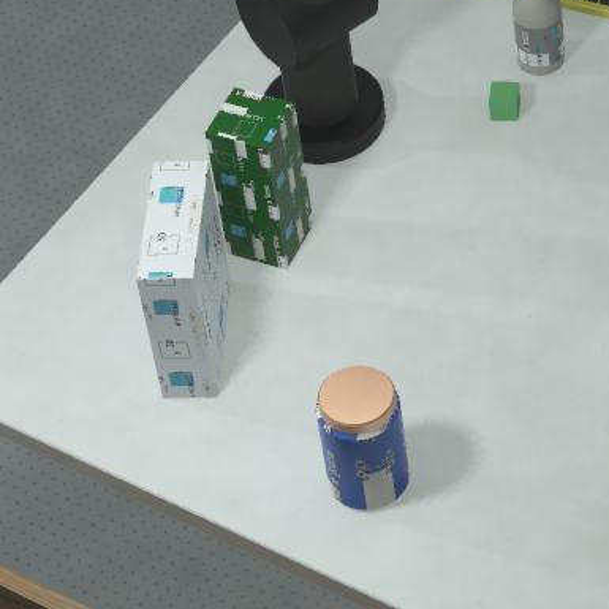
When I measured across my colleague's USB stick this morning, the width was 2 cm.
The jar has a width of 9 cm.
